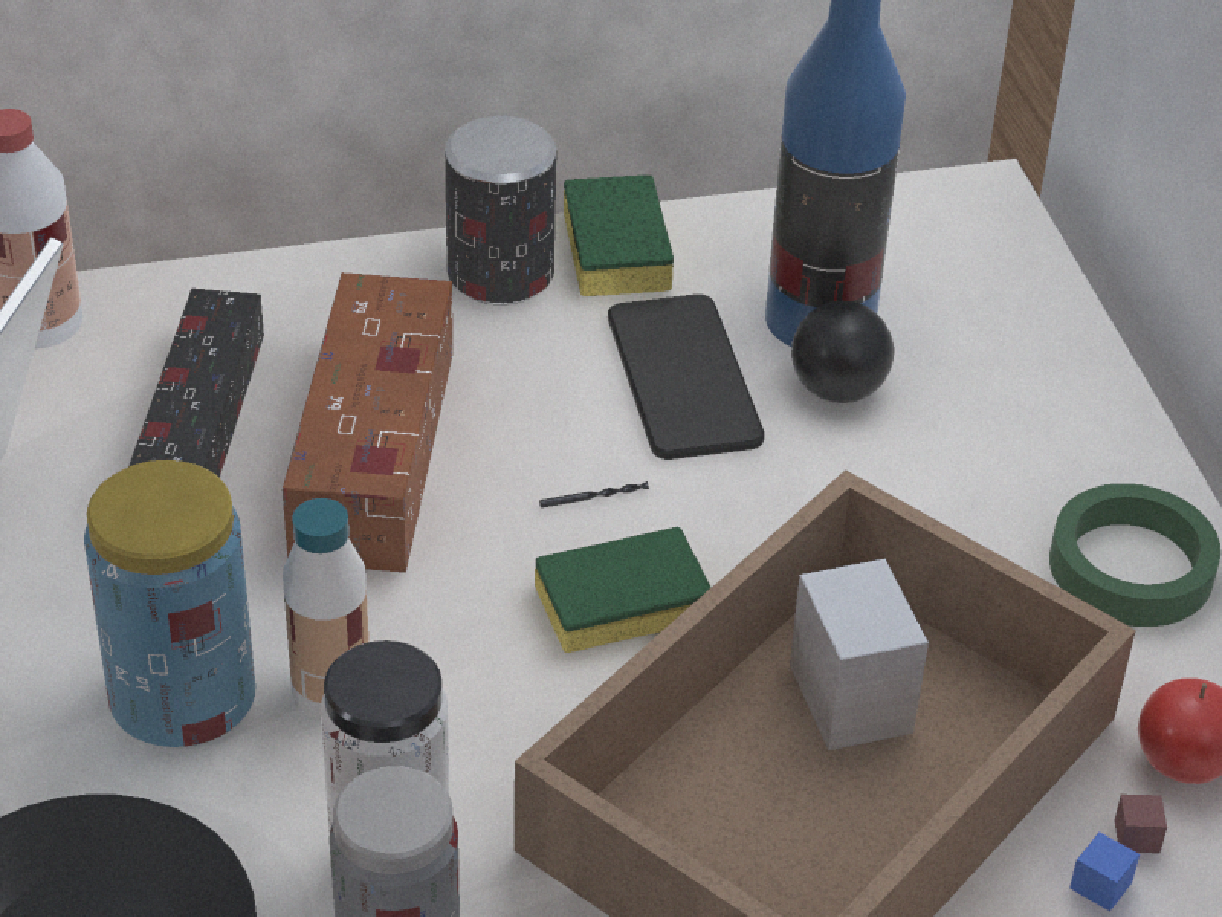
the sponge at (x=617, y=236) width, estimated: 0.07 m
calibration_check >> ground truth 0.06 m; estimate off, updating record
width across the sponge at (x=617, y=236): 0.06 m
